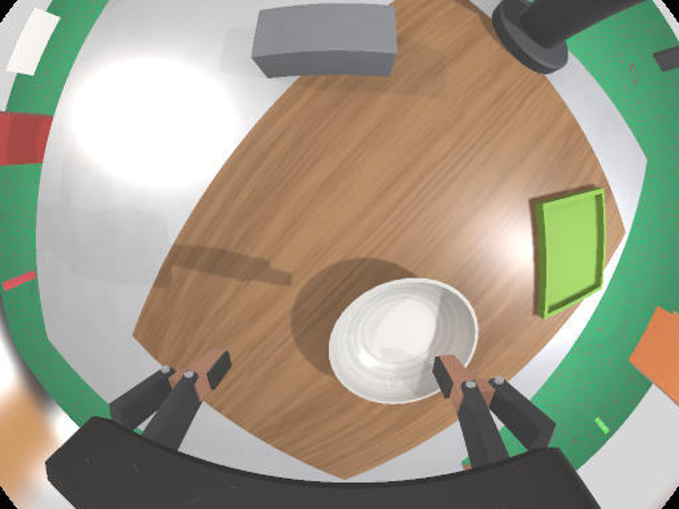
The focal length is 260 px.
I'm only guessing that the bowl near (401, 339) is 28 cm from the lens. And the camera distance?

The range from the camera to the bowl near (401, 339) is 21.8 cm.

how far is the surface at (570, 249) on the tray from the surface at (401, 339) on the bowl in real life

Taking depth into account, the surface at (401, 339) on the bowl and the surface at (570, 249) on the tray are 20.5 cm apart.

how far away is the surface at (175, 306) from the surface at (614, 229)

From the surface at (614, 229) to the surface at (175, 306) it is 52.2 cm.

